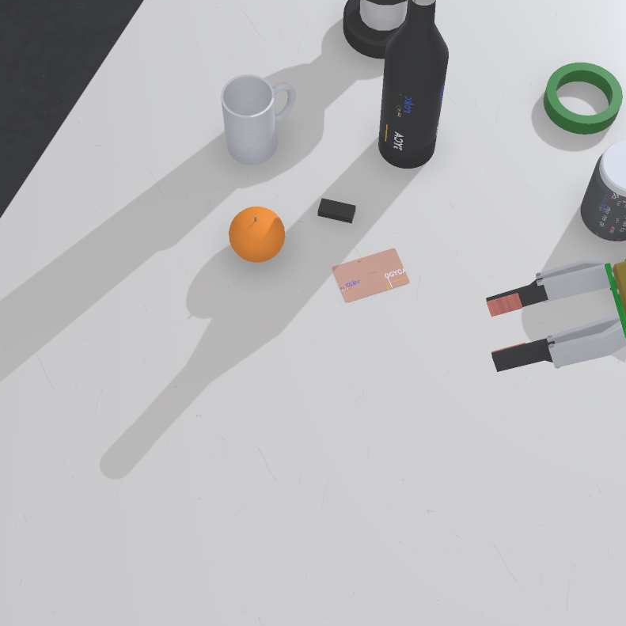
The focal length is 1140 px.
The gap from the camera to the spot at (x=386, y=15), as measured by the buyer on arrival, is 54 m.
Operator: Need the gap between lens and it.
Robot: It looks closer to 1.55 m, so I'd double-check that 54 m.
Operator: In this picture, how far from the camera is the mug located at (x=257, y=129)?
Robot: Its depth is about 1.45 m.
